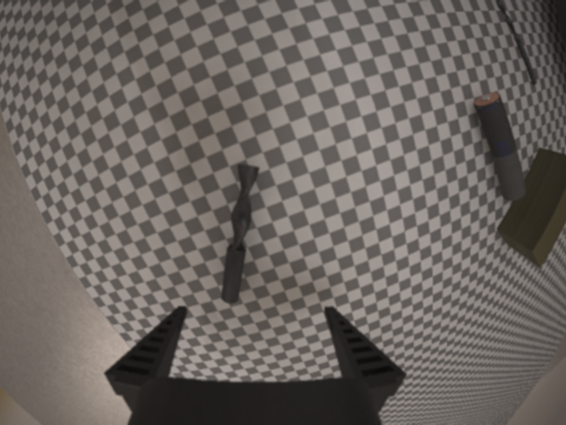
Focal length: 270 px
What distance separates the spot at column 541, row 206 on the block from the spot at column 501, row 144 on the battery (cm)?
5.8 cm
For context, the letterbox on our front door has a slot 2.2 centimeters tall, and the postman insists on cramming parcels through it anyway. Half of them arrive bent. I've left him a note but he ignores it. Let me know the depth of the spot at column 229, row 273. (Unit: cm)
13.1 cm
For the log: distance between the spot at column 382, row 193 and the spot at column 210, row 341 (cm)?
14.1 cm
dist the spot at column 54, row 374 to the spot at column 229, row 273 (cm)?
246.7 cm
